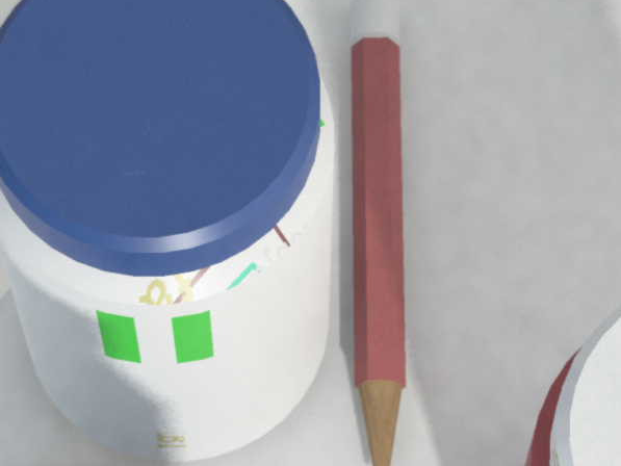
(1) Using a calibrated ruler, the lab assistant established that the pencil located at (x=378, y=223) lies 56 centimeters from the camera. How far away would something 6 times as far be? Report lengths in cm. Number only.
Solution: 336
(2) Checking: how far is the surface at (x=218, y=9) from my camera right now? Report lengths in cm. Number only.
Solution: 45.6
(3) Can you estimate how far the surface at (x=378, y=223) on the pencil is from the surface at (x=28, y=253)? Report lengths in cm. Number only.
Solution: 12
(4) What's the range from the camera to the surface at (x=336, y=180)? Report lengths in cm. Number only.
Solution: 57.5
